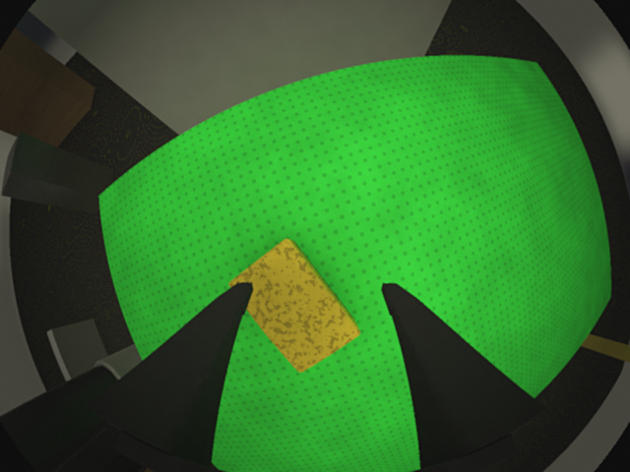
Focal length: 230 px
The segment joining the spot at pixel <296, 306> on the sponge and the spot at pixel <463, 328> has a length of 176 mm.
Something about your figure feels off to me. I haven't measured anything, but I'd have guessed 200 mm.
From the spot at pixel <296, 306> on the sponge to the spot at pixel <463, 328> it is 176 mm.
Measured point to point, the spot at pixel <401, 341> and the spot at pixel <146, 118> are 1677 mm apart.
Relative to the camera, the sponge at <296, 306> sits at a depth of 162 mm.
